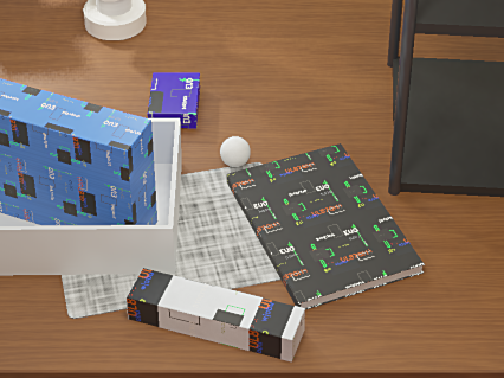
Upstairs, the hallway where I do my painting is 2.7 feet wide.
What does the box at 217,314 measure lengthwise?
0.7 feet
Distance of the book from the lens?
5.1 feet
